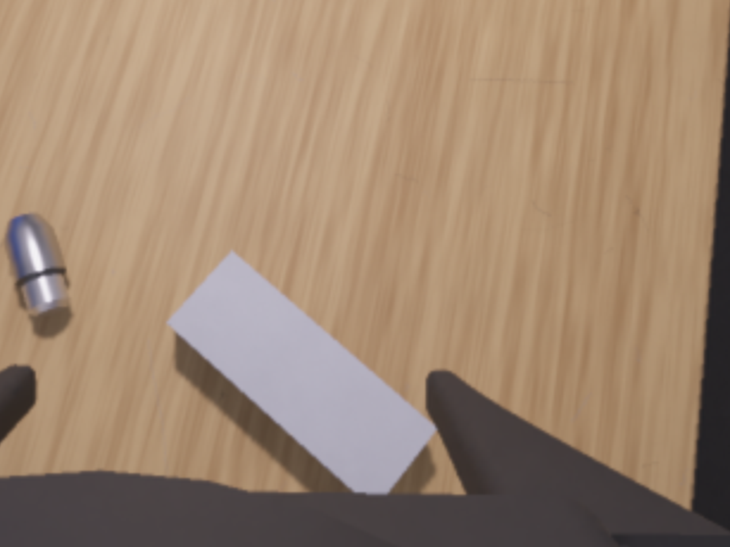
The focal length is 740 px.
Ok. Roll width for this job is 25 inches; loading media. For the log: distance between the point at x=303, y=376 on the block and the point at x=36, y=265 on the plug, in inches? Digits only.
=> 4.2
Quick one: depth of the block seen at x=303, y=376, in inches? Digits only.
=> 10.3
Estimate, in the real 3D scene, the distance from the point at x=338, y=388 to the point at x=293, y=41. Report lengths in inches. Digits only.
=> 5.9
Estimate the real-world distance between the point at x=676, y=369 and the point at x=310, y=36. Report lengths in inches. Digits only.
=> 7.9
